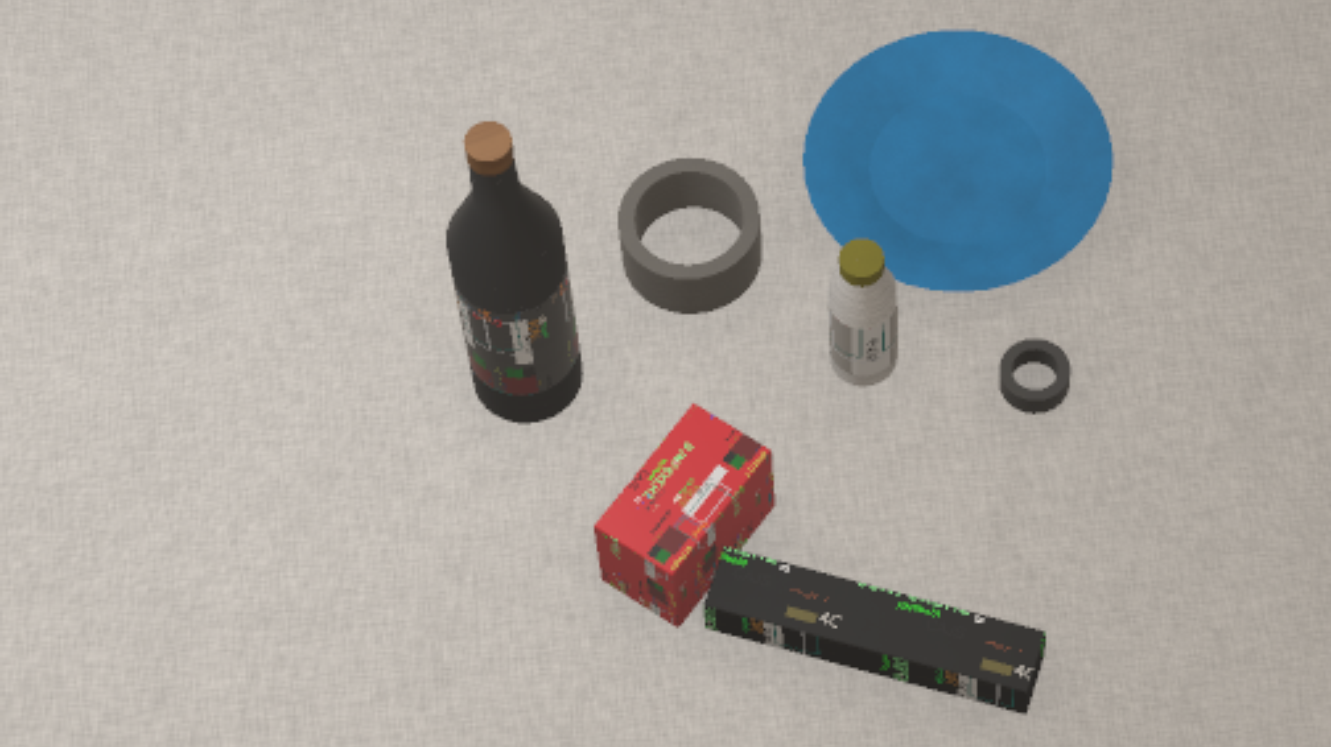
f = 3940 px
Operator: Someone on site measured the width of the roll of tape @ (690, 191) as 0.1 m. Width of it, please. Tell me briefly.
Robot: 0.1 m
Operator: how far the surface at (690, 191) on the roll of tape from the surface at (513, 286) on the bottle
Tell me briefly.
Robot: It comes to 0.27 m.
